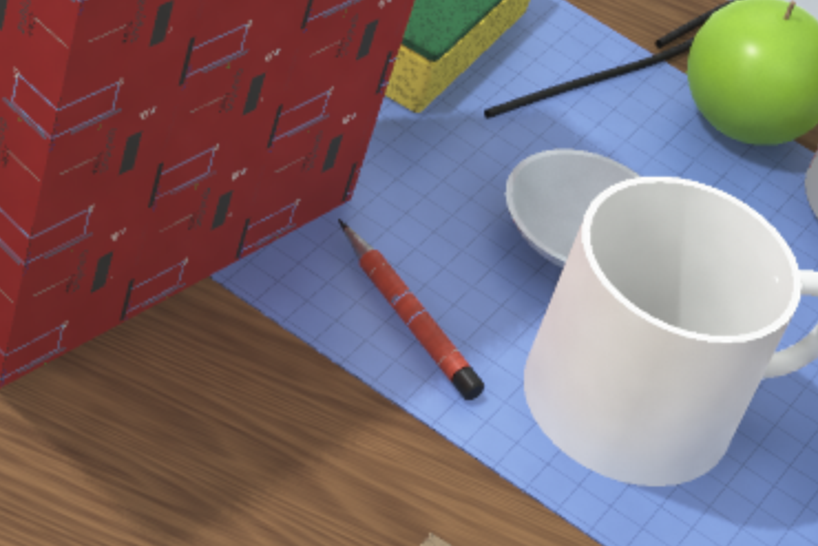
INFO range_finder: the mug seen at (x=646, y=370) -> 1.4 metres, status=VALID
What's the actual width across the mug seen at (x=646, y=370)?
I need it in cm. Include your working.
Depth = 140.0 cm (from the question)
Endpoints: (562, 447), (759, 218)
Size in the image = √((759 − 562)² + (447 − 218)²) = 302 px
Focal length ≈ 2530 px
Real size = depth × size in the image / focal length = 140.0 × 302 / 2530 = 16.7 cm
